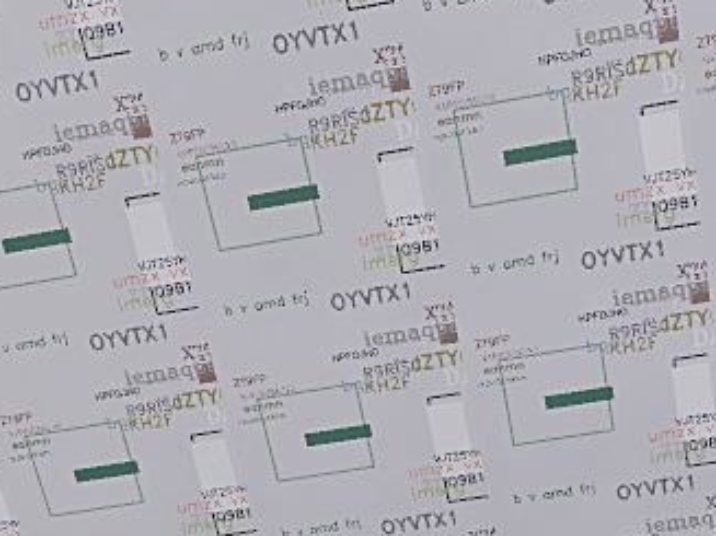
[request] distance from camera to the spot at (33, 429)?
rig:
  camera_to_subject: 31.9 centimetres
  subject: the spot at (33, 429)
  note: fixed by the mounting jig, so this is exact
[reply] 31.9 centimetres
